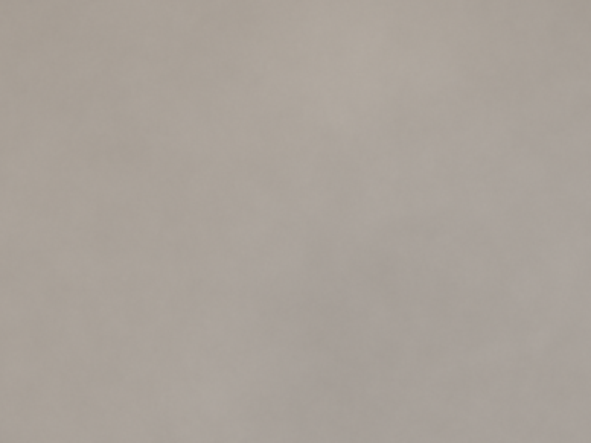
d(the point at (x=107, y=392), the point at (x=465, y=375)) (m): 0.03
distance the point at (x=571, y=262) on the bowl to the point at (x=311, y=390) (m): 0.03
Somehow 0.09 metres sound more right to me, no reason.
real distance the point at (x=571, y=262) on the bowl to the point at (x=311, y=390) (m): 0.03
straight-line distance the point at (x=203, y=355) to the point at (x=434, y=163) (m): 0.03
